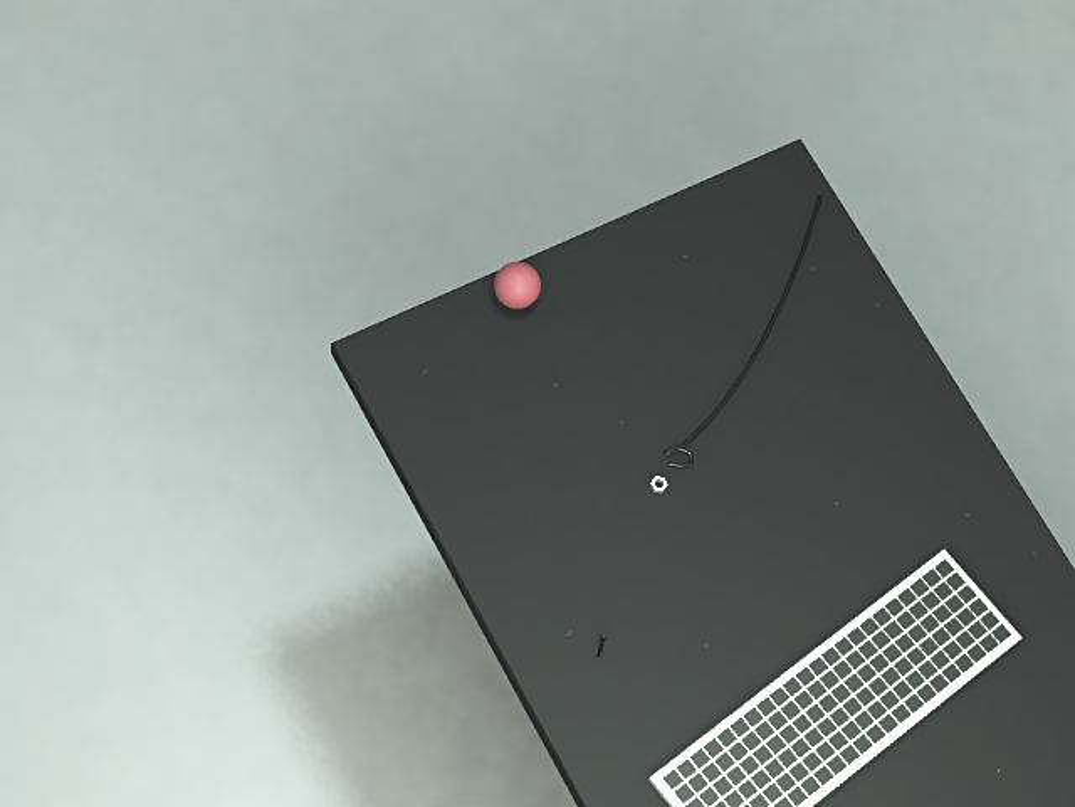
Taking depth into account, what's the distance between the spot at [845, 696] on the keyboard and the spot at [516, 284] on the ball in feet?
1.9 ft

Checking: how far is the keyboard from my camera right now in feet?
8.8 ft

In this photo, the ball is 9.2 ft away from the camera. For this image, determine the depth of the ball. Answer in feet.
9.2 ft

